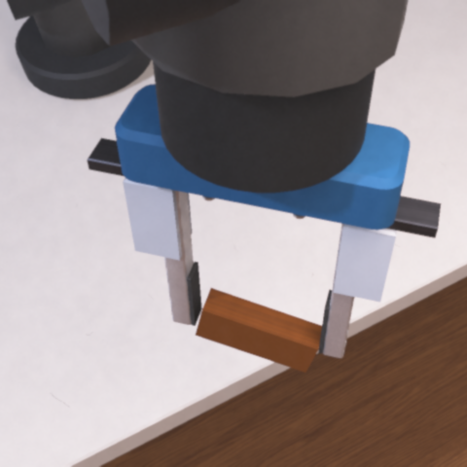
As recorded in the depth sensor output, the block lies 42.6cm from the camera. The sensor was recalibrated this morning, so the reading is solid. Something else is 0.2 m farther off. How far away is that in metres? 0.626 m.
